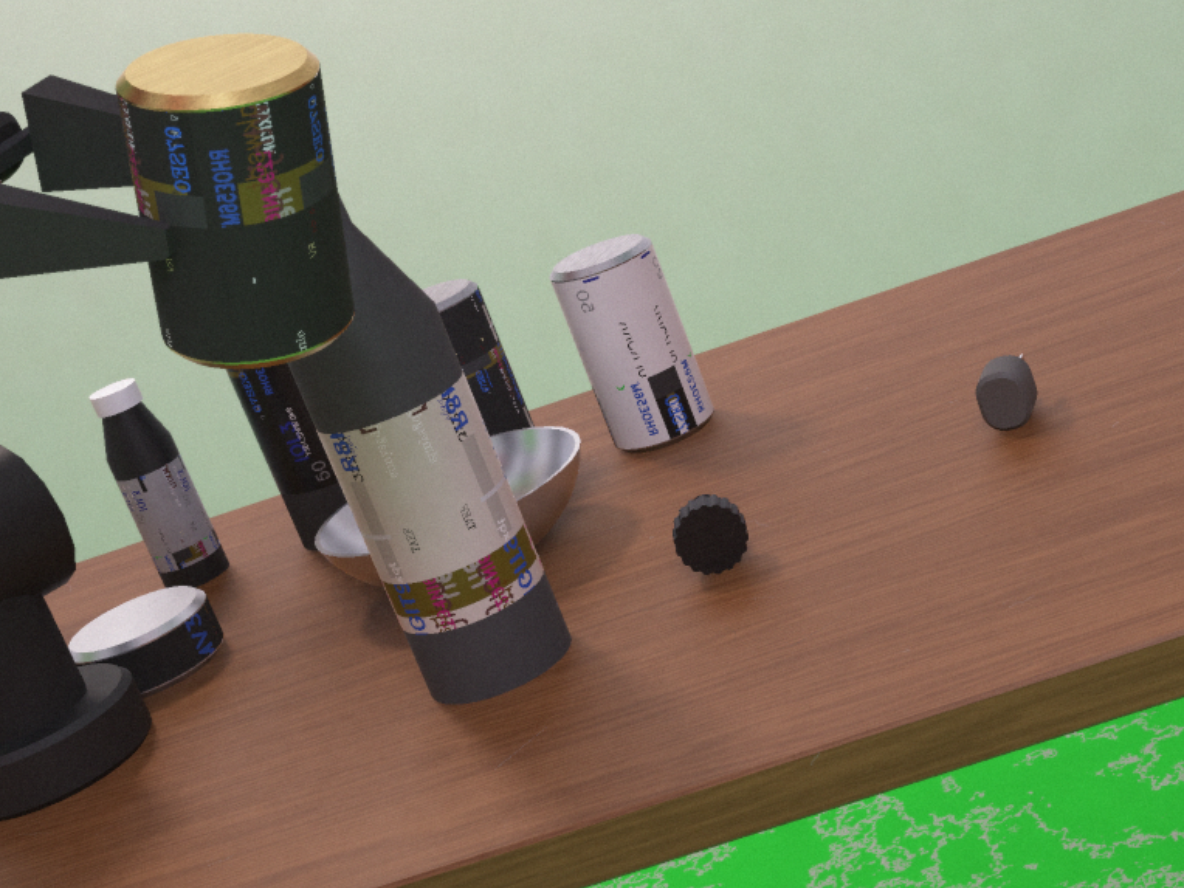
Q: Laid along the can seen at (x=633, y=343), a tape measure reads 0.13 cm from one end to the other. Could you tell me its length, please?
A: That 0.13 cm doesn't fit this picture. I'd estimate 0.13 m.
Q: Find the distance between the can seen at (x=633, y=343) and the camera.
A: 1.4 m.
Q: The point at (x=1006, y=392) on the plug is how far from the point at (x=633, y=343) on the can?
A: It's about 0.27 m.
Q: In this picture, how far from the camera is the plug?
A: Estimated at 1.24 m.
